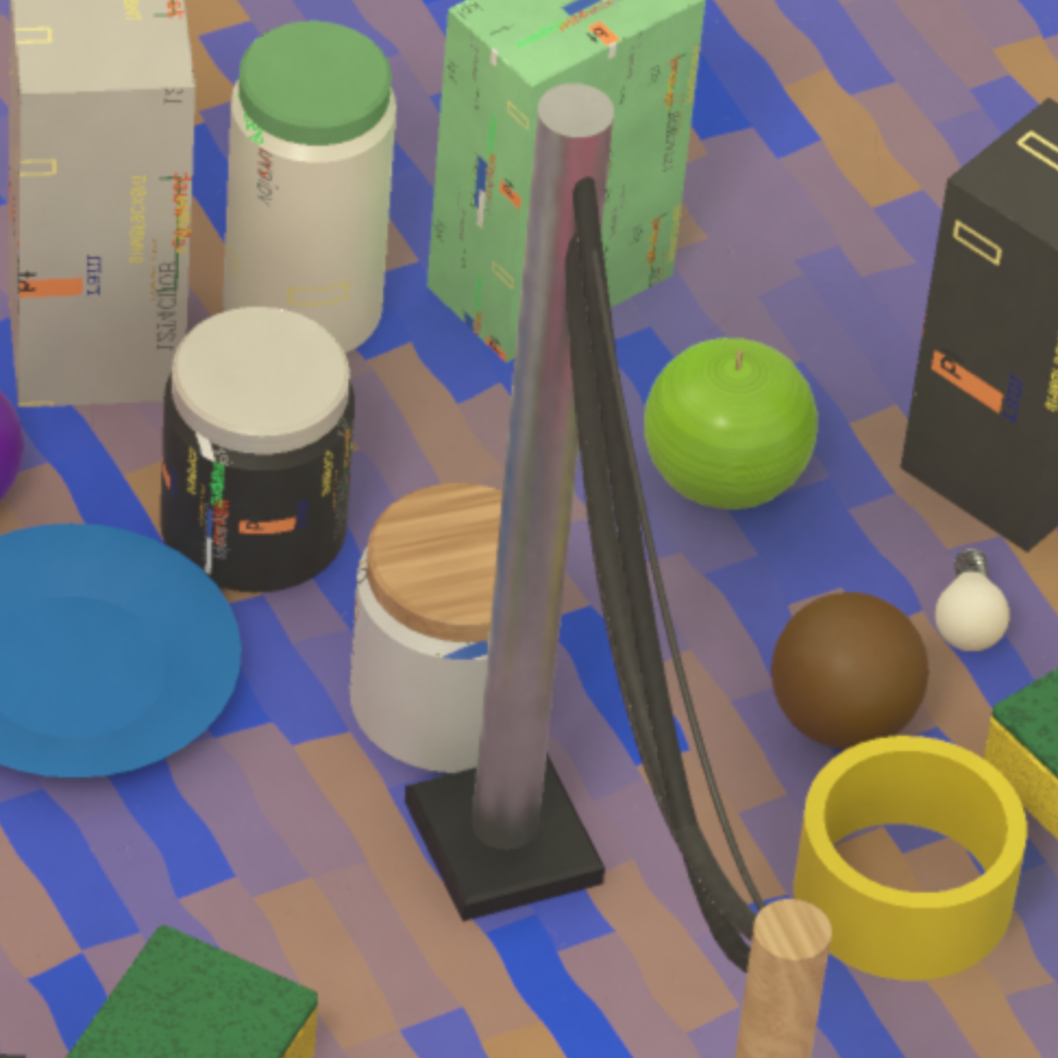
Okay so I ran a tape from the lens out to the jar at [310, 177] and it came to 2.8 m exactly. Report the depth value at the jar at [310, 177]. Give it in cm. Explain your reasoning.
Depth ≈ 280.0 cm (your figure)
No estimate is needed, so the answer is 280.0 cm.
